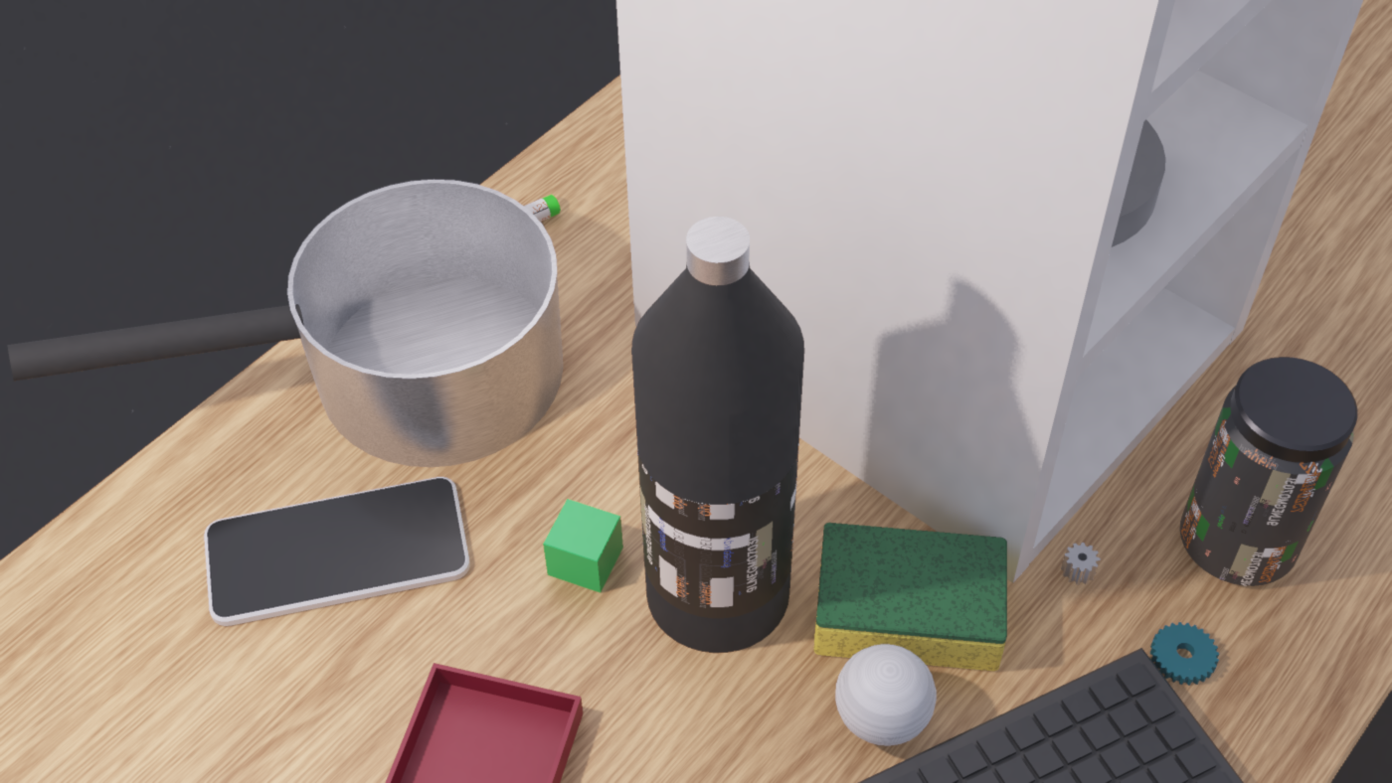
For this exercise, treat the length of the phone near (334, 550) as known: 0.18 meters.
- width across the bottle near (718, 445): 0.096 meters
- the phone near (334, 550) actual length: 0.18 meters
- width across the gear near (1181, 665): 0.044 meters
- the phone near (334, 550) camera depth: 1.217 meters
